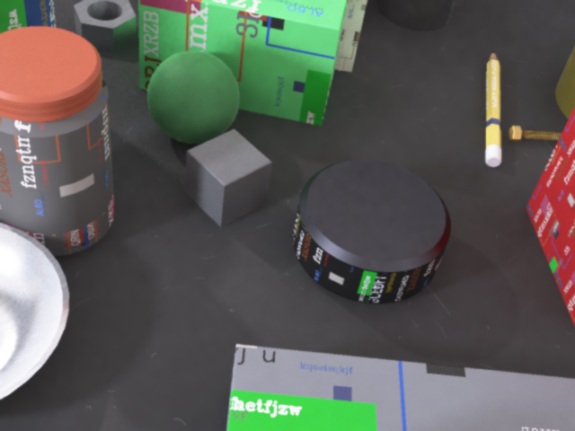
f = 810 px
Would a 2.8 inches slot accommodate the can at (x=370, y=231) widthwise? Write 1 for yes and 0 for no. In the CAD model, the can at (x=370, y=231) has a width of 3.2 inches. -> 0
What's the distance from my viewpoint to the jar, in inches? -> The camera is separated from the jar by 14.6 inches.
